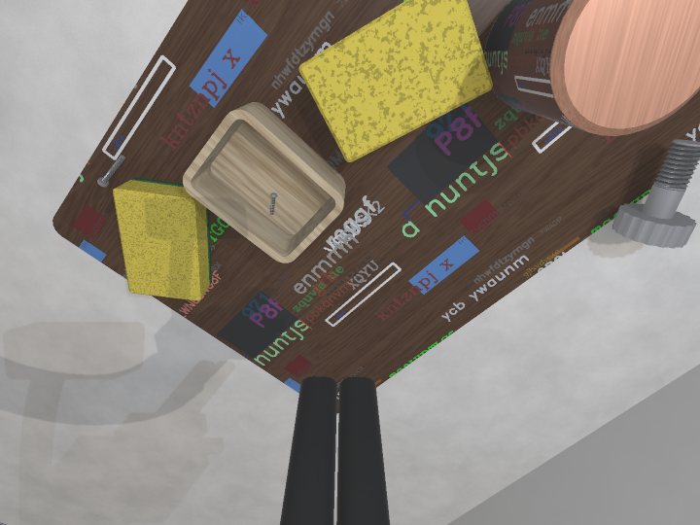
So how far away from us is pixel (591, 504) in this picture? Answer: Roughly 48.3 cm from the viewpoint.
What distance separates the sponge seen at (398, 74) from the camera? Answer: About 23.1 cm.
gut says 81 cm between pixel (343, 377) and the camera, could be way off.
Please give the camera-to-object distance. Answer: About 40.6 cm from the camera.
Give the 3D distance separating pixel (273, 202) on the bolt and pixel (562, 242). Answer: About 24.6 cm apart.
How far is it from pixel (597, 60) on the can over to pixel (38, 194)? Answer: My estimate is 39.6 cm.
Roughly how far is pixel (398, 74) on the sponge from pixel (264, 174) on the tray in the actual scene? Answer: Close to 12.6 cm.
